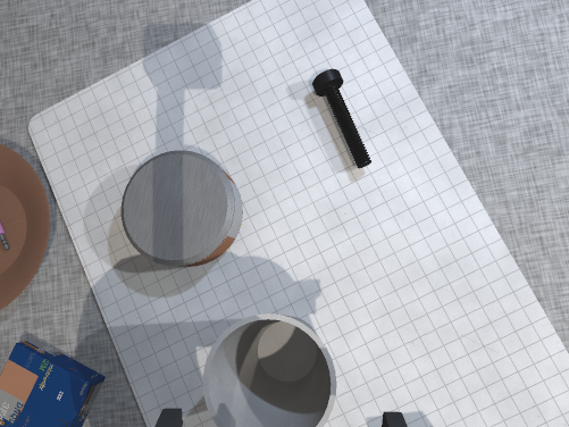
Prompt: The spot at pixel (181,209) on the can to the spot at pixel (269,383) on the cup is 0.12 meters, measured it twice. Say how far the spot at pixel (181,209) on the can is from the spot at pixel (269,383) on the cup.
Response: I get 0.12 meters.

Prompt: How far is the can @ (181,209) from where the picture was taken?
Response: 0.249 meters from the camera.

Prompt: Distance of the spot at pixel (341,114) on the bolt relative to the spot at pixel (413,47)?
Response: I get 0.075 meters.

